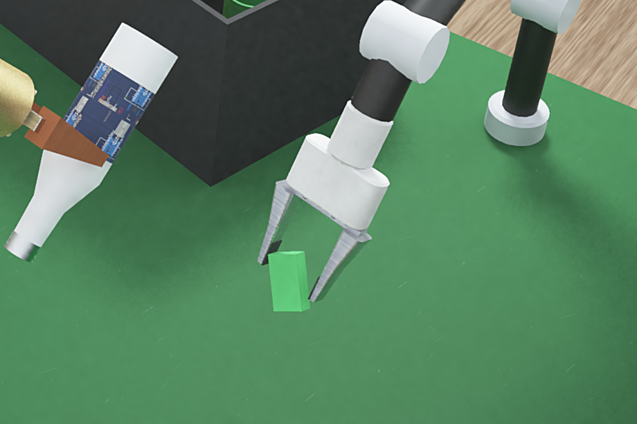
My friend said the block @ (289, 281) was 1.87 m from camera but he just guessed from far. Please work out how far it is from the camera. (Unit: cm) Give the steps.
True size ~ 3.5 cm
Edges: (270, 283), (306, 279)
Size in the image = sqrt((306 - 270)**2 + (283 - 279)**2) = 36 px
Focal length ~ 1600 px
Depth = focal length * true size / size in the image = 1600 * 3.5 / 36 = 155.6 cm
